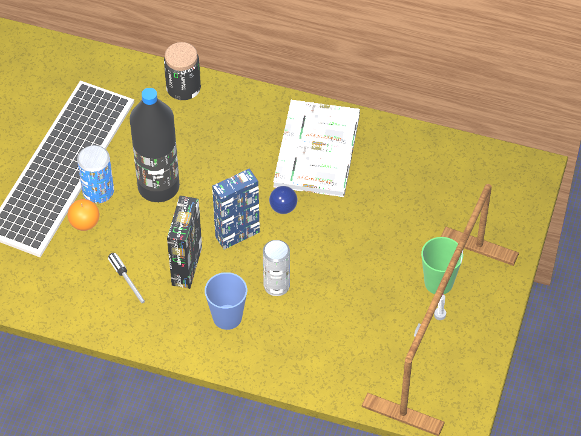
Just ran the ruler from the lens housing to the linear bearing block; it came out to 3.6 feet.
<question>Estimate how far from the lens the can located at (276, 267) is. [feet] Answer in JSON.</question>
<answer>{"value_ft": 12.1}</answer>
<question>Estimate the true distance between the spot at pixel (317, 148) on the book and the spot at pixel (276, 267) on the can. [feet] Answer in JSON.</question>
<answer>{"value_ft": 1.2}</answer>
